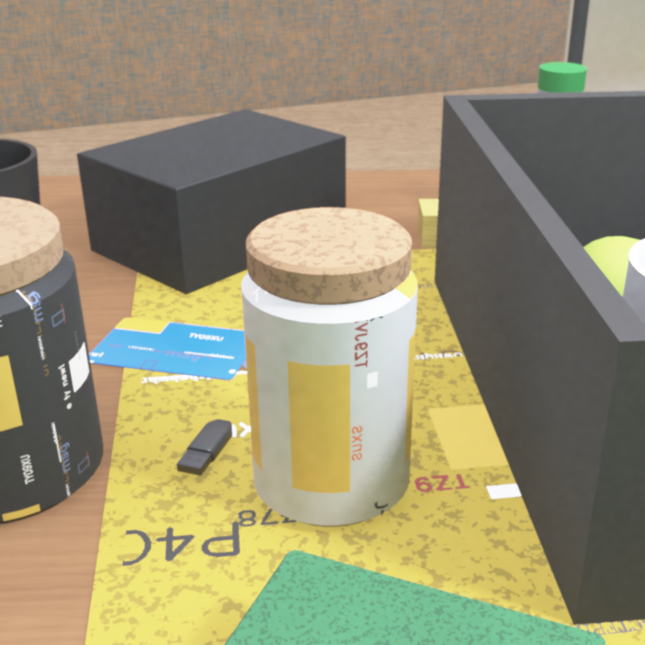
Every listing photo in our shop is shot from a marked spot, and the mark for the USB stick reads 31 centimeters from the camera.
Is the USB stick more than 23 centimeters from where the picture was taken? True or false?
true
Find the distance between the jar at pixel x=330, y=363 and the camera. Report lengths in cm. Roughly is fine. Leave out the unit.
25
